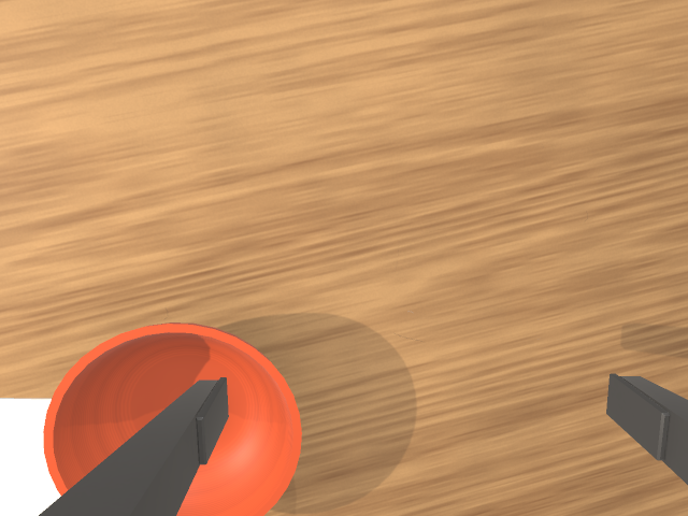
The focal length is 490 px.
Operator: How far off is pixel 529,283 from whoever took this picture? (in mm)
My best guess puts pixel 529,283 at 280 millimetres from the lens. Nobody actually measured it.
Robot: 205 millimetres.
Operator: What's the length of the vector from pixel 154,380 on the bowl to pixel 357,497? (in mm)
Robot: 102 millimetres.
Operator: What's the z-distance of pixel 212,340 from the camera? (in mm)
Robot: 178 millimetres.
